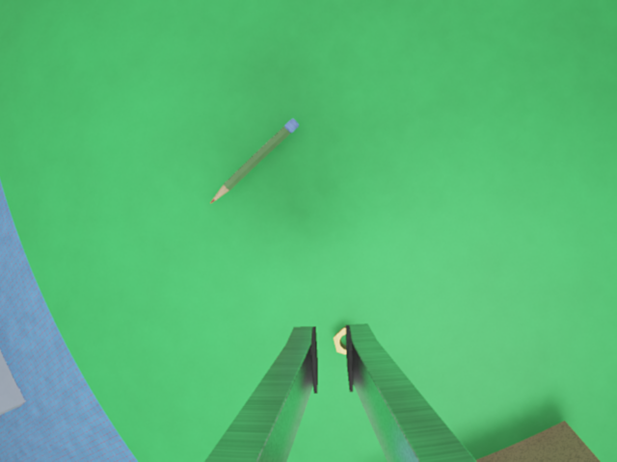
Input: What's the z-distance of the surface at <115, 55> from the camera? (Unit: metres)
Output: About 0.334 m
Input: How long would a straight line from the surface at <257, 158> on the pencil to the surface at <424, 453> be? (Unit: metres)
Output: About 0.249 m
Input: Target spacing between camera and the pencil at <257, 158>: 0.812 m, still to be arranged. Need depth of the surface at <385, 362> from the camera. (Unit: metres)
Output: About 0.128 m
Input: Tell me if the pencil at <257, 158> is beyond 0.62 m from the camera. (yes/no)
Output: No
